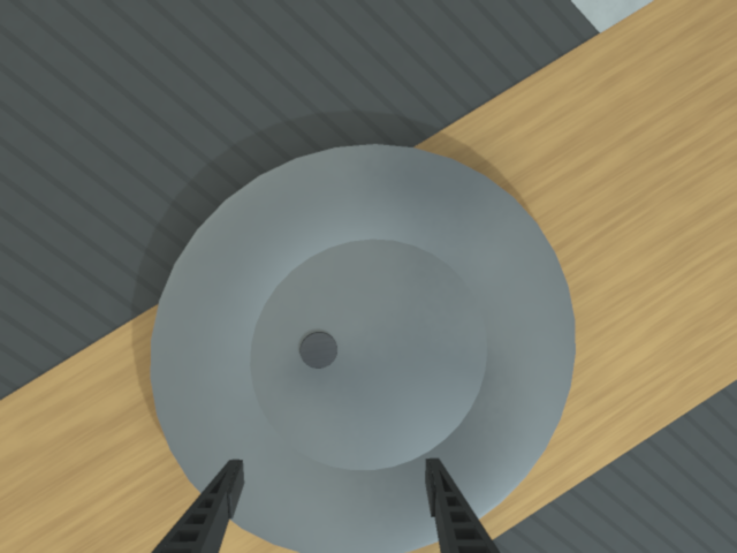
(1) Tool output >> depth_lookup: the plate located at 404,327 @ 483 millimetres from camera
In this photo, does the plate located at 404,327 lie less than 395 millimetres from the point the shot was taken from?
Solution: Nope.
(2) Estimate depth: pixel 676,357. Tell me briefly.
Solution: 538 millimetres.
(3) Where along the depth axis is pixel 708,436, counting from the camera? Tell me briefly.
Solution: The depth is 562 millimetres.
